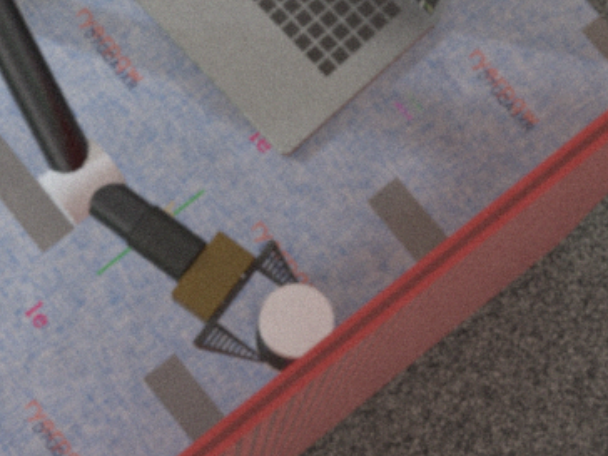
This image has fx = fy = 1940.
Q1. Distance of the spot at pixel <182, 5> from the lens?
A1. Roughly 2.09 metres

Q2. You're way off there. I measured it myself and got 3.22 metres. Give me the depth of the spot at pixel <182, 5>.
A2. 3.22 metres

